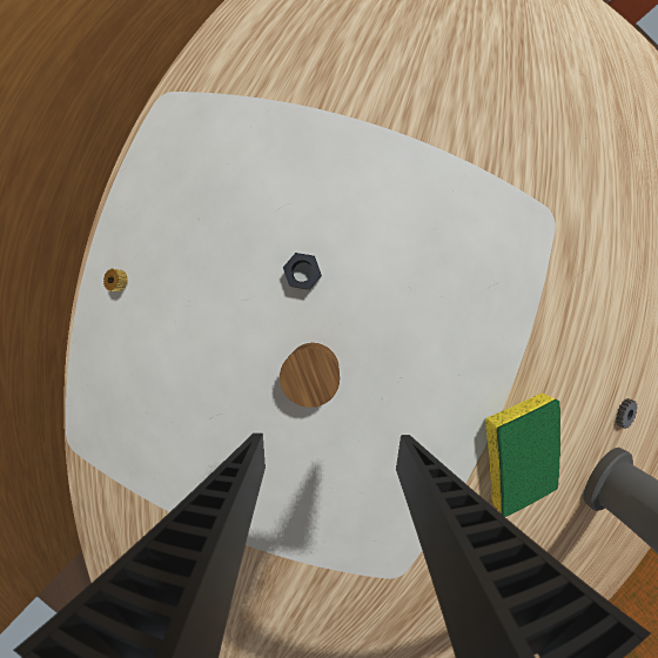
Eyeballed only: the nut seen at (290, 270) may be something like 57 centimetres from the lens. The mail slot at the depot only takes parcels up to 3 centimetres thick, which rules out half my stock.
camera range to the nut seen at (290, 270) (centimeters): 22
